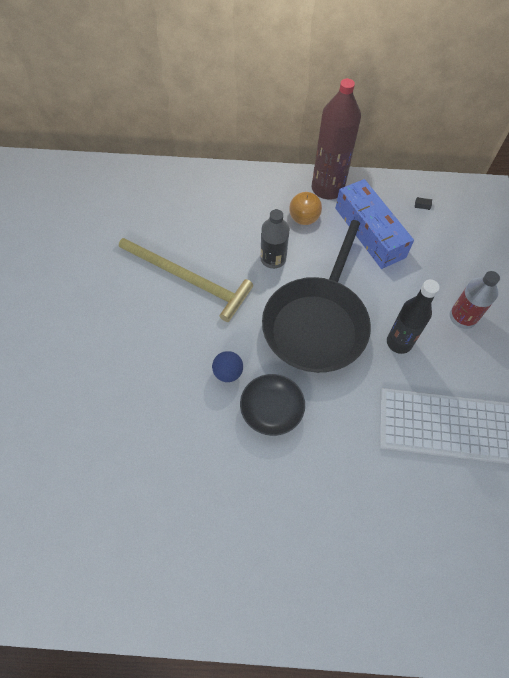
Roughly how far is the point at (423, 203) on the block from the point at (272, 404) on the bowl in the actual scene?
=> 26.4 inches.
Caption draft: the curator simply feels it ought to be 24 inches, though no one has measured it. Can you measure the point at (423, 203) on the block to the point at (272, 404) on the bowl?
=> 26.4 inches.
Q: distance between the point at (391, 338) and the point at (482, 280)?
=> 8.6 inches.
